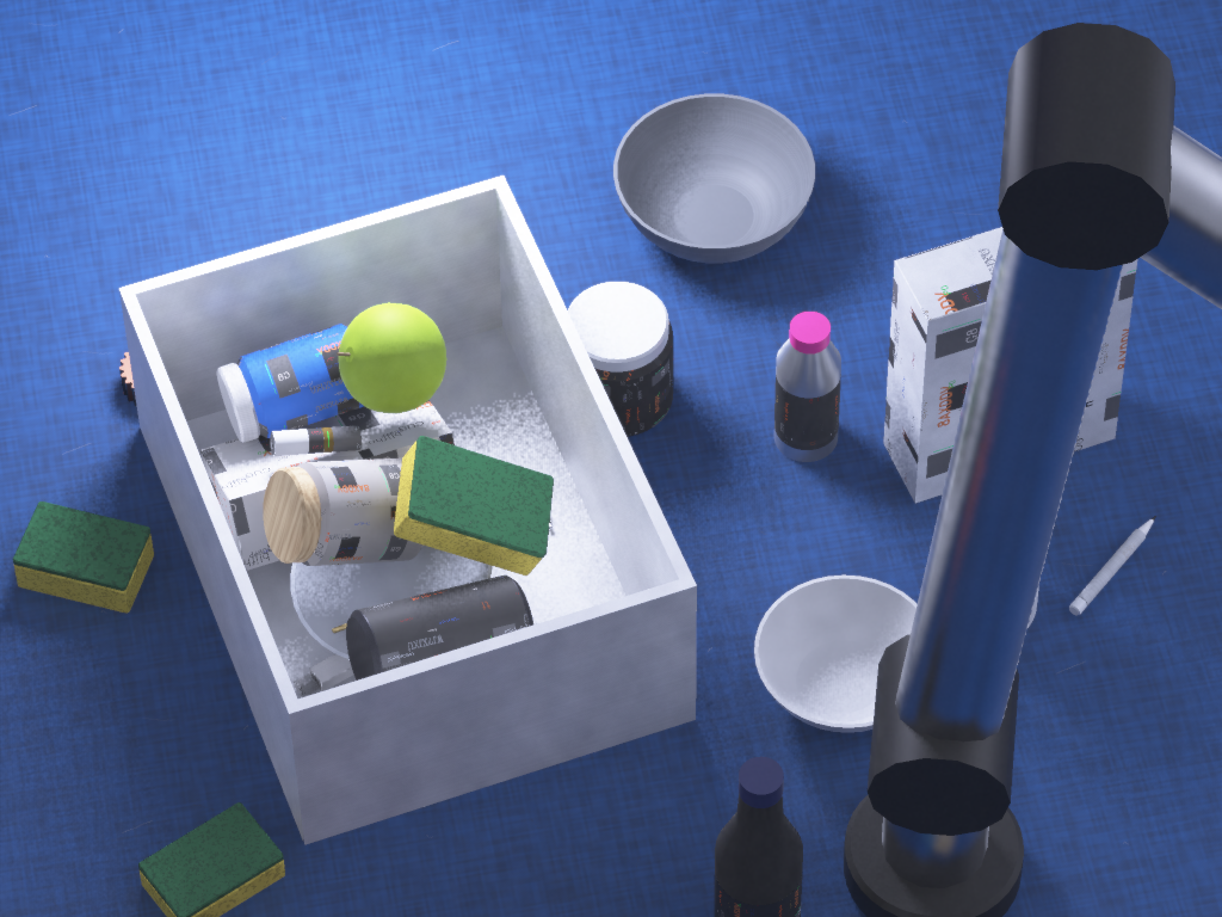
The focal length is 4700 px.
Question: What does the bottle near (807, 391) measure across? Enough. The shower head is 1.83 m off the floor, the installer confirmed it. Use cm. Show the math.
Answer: Distance ≈ 349.8 cm
Endpoints: (776, 385), (839, 387)
Size in pixels = √((839 − 776)² + (387 − 385)²) = 63 px
Physical size = distance × size in pixels ÷ focal length = 349.8 × 63 ÷ 4700 = 4.7 cm
